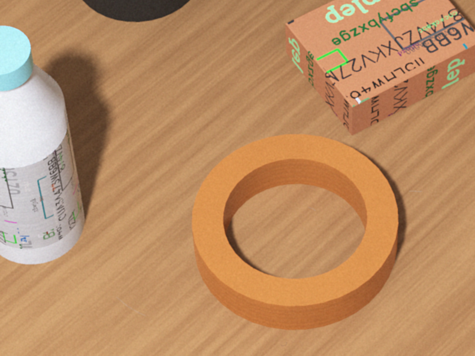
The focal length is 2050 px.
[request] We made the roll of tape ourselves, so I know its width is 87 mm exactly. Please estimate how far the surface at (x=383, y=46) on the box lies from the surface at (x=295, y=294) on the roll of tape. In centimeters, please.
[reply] ~13.5 cm
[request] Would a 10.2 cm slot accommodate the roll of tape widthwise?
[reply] Yes
